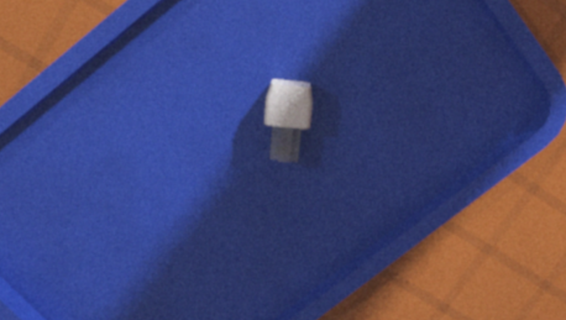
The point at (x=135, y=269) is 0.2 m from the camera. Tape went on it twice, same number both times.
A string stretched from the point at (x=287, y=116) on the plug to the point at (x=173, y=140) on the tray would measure 0.04 m.
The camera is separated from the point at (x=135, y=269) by 0.2 m.
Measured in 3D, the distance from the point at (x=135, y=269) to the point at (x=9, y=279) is 0.04 m.
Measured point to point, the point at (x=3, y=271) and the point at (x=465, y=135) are 0.16 m apart.
